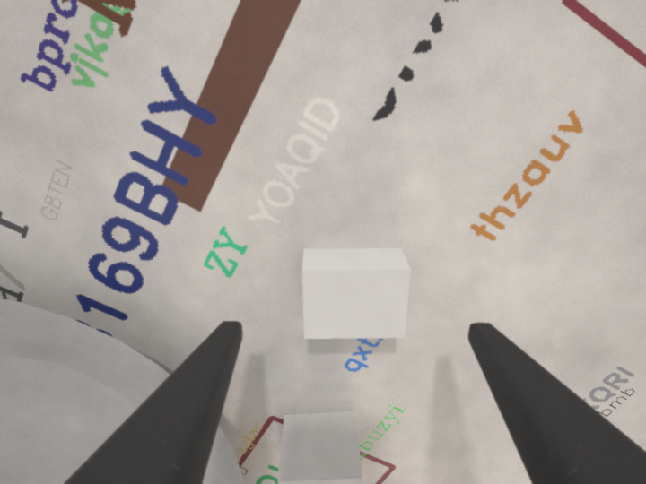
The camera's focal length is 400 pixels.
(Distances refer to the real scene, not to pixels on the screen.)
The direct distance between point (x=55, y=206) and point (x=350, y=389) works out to 0.158 m.
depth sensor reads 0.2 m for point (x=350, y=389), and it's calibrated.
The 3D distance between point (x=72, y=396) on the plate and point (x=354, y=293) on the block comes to 0.152 m.
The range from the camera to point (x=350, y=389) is 0.2 m.
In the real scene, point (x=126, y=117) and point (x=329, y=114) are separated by 0.075 m, point to point.
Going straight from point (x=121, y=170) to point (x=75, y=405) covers 0.125 m.
